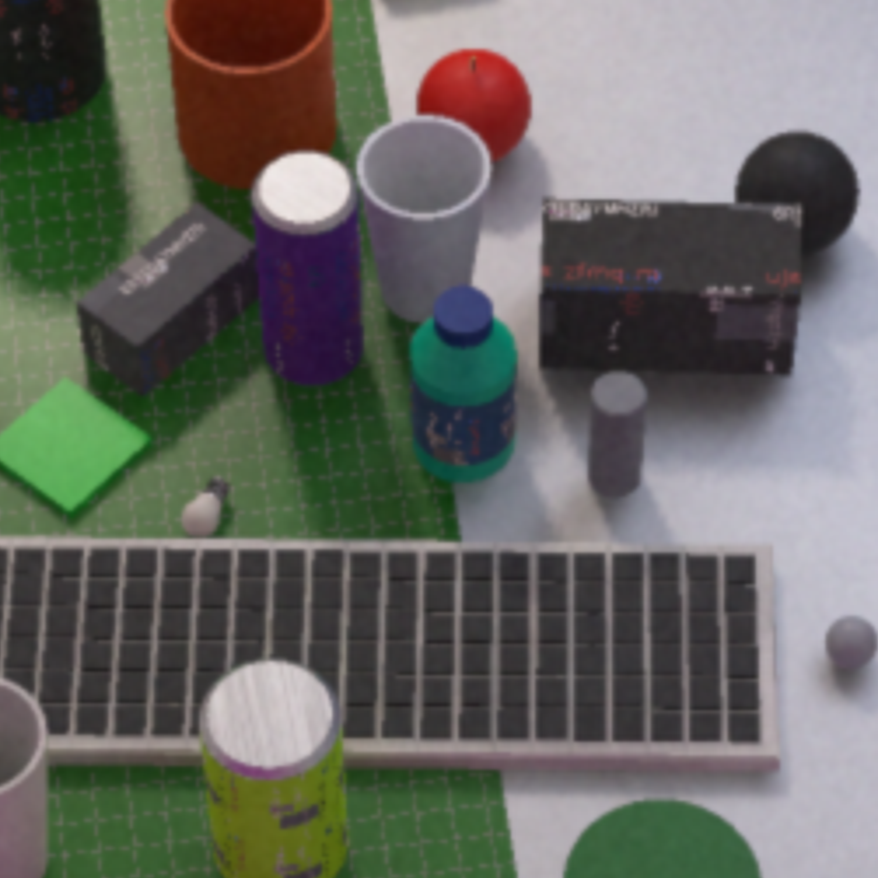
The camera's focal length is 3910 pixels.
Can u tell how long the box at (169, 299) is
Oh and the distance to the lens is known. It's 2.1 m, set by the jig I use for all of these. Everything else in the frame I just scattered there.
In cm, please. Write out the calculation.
Distance = 210.0 cm (from the question)
Endpoints: (94, 362), (243, 235)
Size in the image = √((243 - 94)² + (362 - 235)²) = 196 px
Physical size = distance × size in the image / focal length = 210.0 × 196 / 3910 = 10.5 cm
